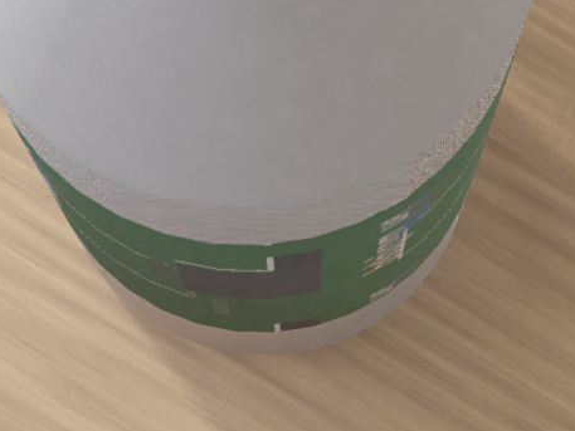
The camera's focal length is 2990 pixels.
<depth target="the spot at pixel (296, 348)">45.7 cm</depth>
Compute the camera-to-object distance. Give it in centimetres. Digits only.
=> 45.7
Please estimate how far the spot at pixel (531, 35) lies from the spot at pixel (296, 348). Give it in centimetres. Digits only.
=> 6.2
